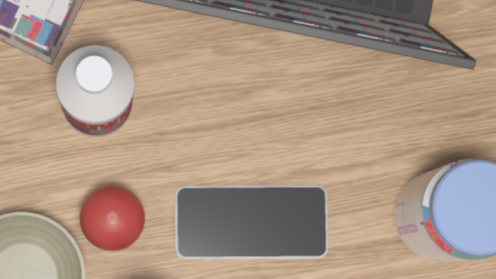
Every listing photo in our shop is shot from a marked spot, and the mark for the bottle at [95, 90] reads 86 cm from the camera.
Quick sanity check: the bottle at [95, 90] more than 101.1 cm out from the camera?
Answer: no
